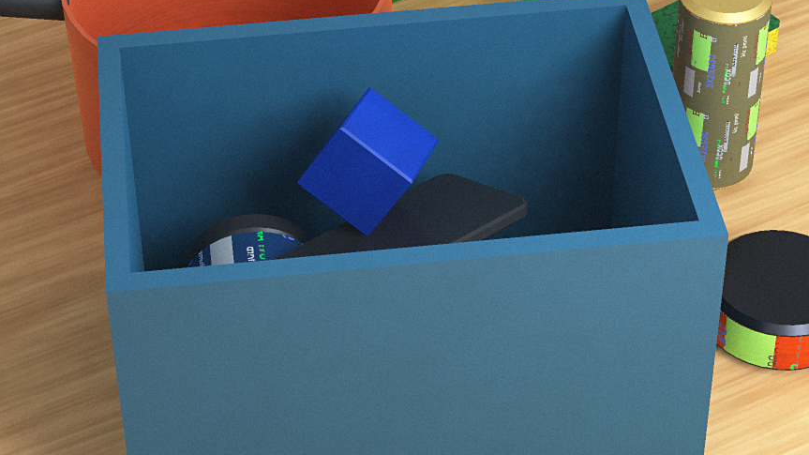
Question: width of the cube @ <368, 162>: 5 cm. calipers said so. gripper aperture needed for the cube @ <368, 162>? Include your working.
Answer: True size ≈ 5.0 cm (given)
There's nothing to calculate: the width is 5.0 cm.
